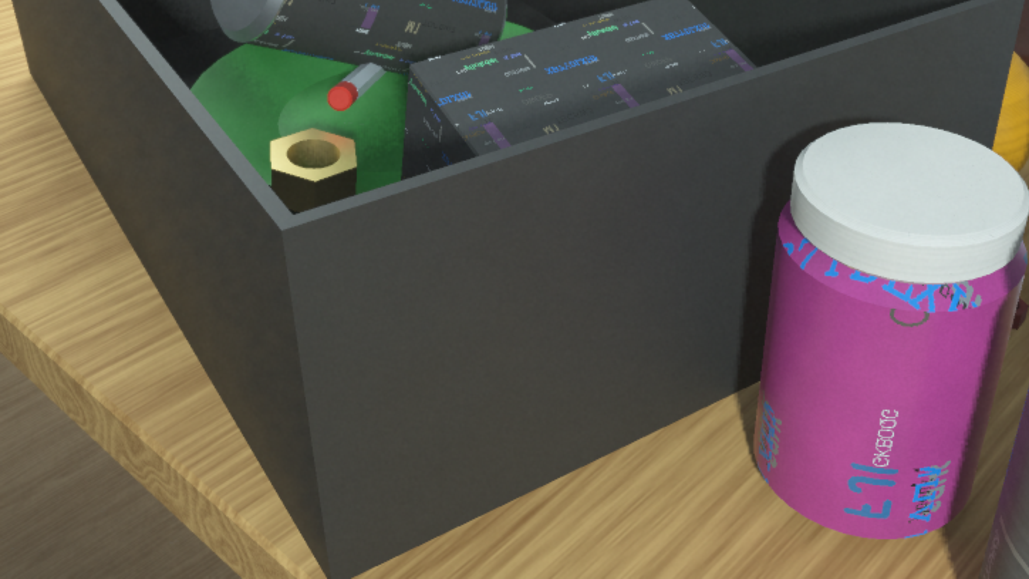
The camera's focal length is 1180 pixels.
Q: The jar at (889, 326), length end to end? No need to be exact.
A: 0.12 metres
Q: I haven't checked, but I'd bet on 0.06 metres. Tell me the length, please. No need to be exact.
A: 0.12 metres
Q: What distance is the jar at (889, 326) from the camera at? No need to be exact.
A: 0.3 metres
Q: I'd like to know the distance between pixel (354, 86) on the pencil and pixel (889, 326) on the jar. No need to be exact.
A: 0.26 metres
